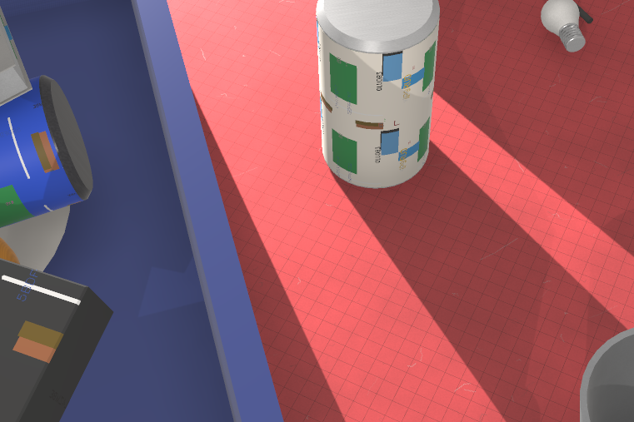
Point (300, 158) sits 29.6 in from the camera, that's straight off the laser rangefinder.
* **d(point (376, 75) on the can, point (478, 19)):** 9.2 in
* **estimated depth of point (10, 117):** 25.1 in
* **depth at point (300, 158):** 29.6 in
